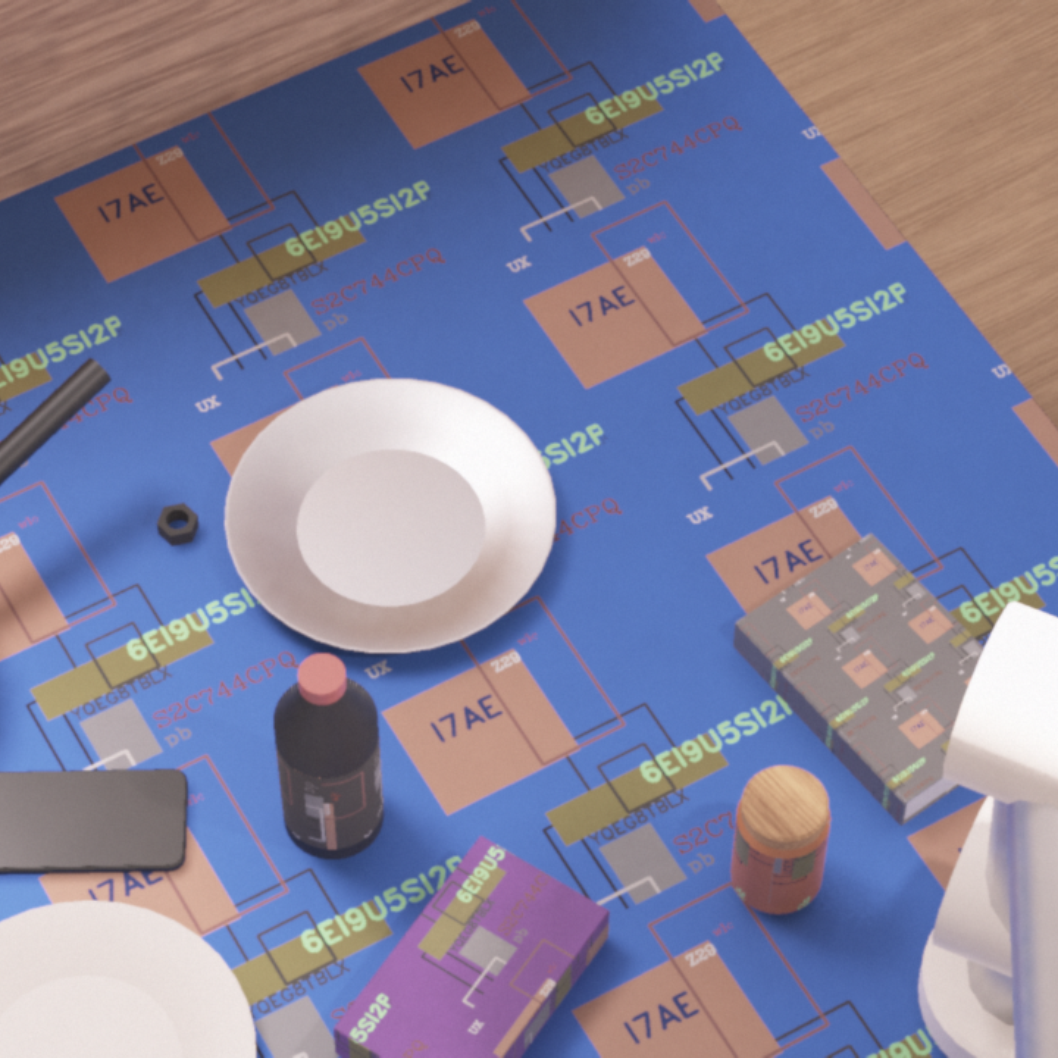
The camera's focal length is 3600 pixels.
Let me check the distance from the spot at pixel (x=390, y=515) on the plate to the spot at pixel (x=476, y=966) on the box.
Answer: It comes to 38 centimeters.
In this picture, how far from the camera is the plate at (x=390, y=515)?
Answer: Its depth is about 255 centimeters.
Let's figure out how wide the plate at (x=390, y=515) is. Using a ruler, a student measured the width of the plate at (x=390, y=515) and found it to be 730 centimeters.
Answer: That 730 centimeters doesn't fit this picture. I'd estimate 23 centimeters.
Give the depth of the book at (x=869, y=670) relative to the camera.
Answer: 244 centimeters or so.
